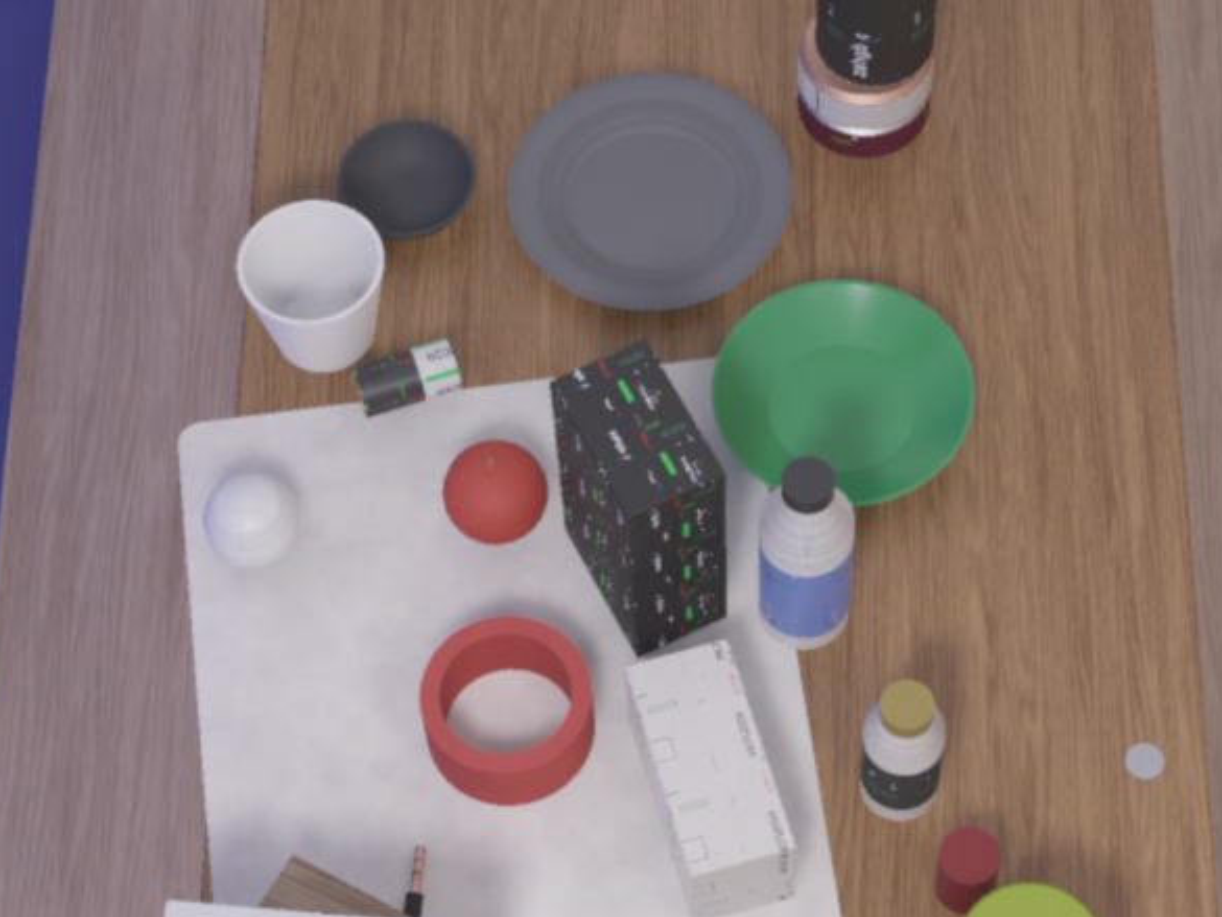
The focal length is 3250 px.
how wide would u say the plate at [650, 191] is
About 0.6 ft across.
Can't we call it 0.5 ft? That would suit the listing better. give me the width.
It measures about 0.6 ft.
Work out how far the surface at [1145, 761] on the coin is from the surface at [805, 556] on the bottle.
Close to 0.8 ft.
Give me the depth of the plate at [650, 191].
6.8 ft from the camera.
